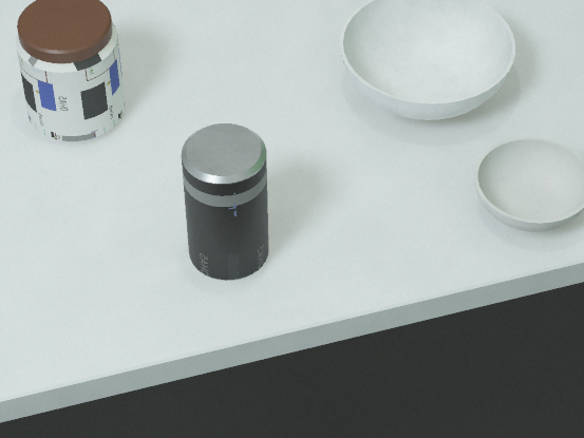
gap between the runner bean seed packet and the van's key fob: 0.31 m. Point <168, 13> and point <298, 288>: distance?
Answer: I'd say 0.37 m.
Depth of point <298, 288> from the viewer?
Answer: Roughly 1.31 m.
